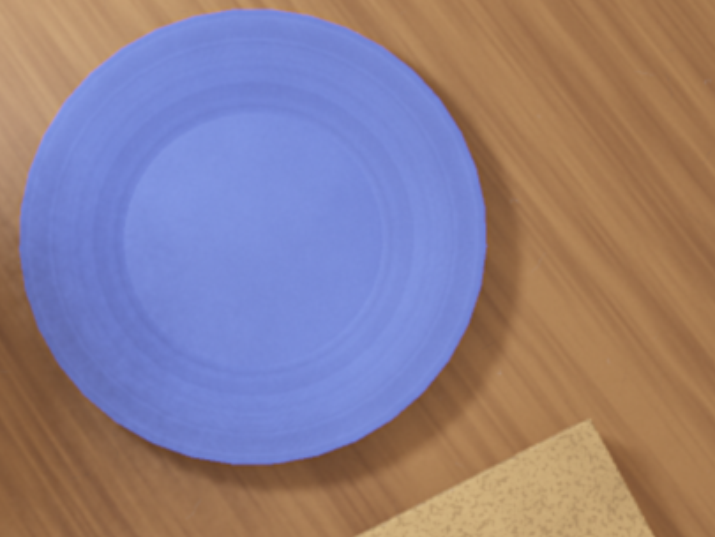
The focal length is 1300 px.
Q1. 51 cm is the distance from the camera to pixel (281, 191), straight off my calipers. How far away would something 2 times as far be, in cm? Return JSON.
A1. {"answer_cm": 102}

